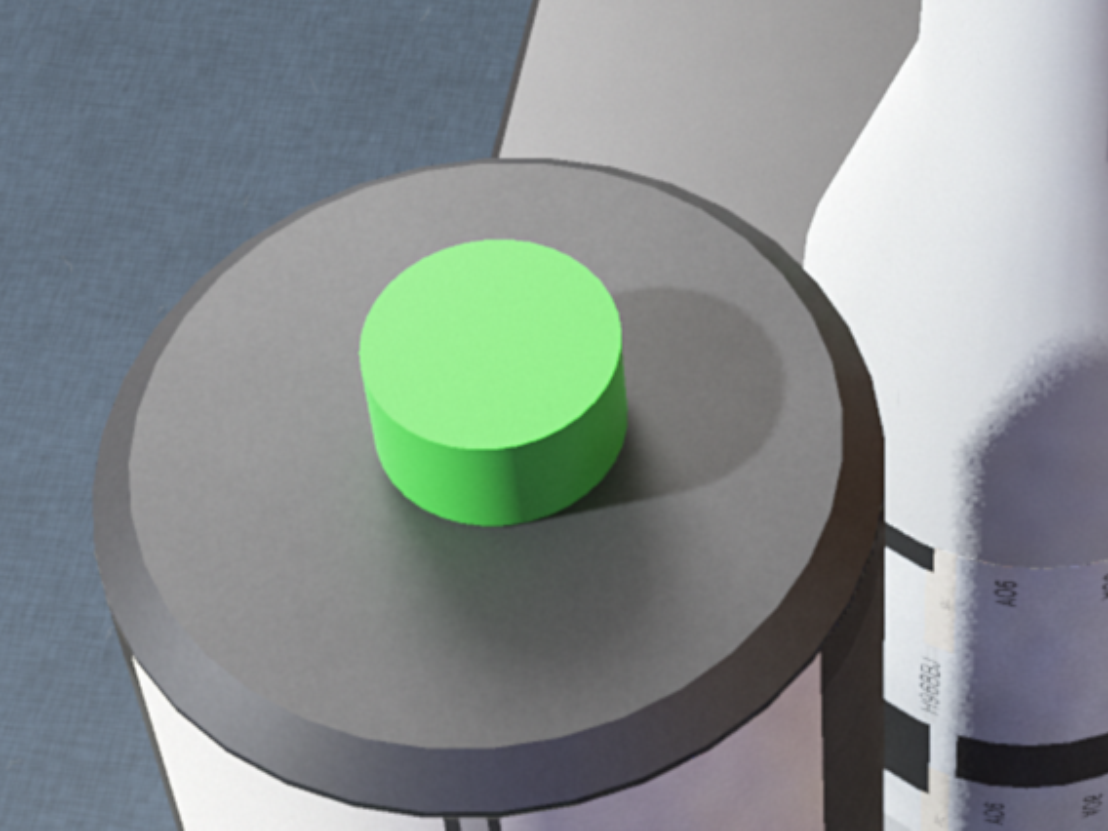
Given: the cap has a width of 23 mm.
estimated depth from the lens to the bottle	412 mm.
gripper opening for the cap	23 mm.
